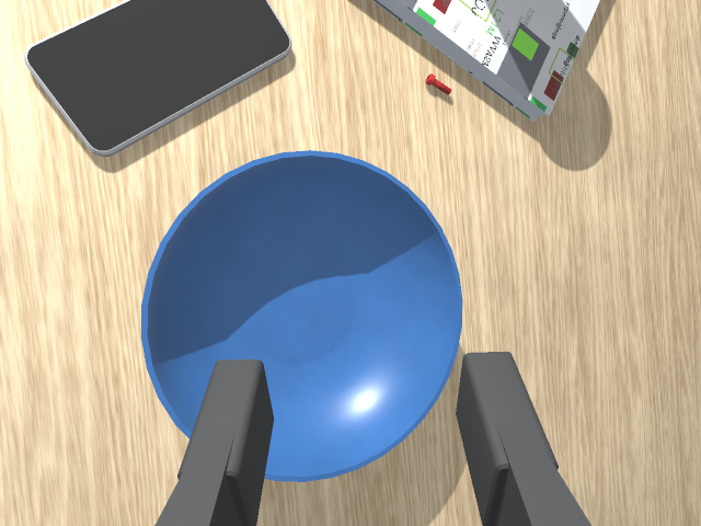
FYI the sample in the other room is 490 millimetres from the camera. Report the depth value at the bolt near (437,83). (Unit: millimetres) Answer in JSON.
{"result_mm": 341}
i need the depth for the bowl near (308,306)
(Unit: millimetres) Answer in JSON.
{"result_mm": 313}
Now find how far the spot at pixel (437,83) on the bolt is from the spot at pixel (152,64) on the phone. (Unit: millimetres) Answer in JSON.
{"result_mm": 195}
